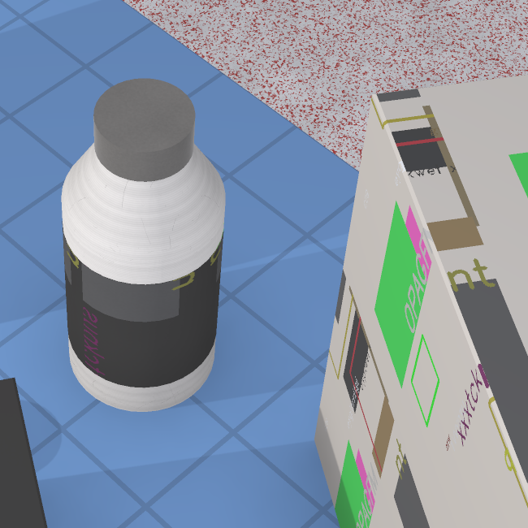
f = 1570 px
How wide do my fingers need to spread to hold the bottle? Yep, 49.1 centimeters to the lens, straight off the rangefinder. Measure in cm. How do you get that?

Depth = 49.1 cm (given)
Edges: (63, 240), (222, 249)
Apparent size = √((222 − 63)² + (249 − 240)²) = 159 px
Real size = depth × apparent size ÷ focal length = 49.1 × 159 ÷ 1570 = 5.0 cm
